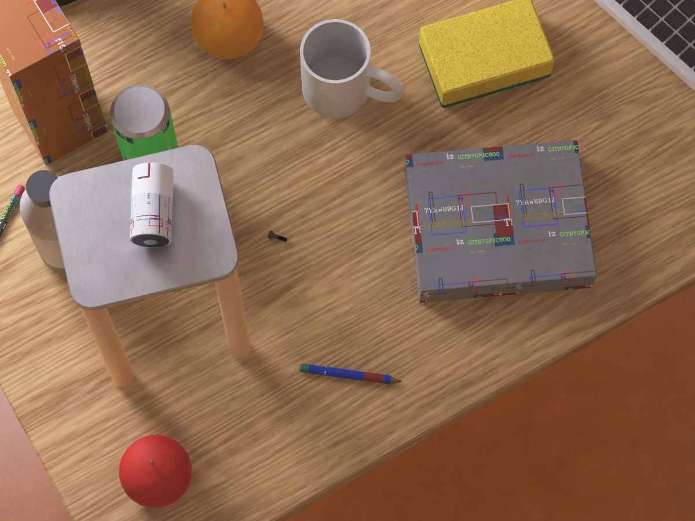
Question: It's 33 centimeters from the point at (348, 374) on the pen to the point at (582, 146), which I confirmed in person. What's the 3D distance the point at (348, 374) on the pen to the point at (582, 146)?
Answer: 33 centimeters

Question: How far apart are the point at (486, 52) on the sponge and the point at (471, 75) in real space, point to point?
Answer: 3 centimeters

